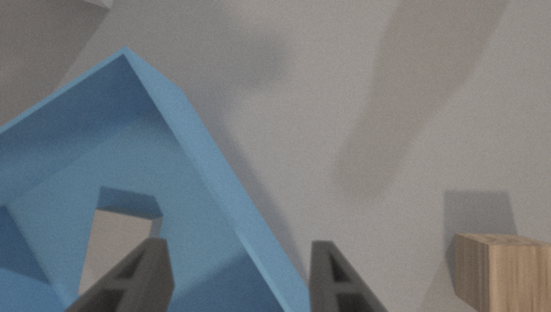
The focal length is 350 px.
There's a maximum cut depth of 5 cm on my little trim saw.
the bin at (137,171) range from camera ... 21 cm
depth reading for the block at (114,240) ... 19 cm
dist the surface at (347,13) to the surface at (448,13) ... 6 cm
